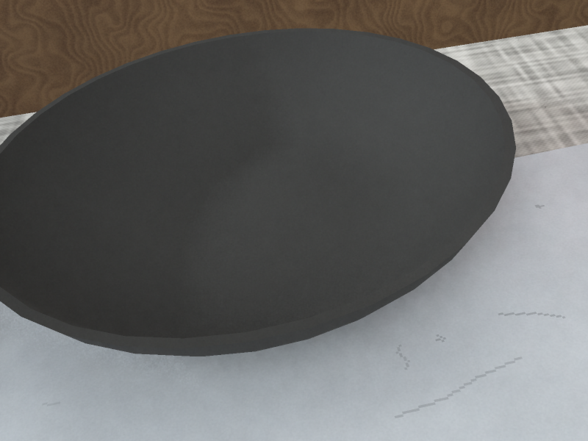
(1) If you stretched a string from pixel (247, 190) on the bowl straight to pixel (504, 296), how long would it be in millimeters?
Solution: Measured point to point, pixel (247, 190) on the bowl and pixel (504, 296) are 101 mm apart.
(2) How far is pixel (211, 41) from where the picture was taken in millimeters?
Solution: Pixel (211, 41) has a depth from the camera of 282 mm.
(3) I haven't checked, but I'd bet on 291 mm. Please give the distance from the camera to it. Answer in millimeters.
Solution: The distance from the camera to pixel (211, 41) is 282 mm.
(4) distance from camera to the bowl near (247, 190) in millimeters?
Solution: The bowl near (247, 190) sits 250 mm from the camera.
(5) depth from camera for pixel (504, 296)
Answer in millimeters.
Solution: Pixel (504, 296) is at a depth of 198 mm.
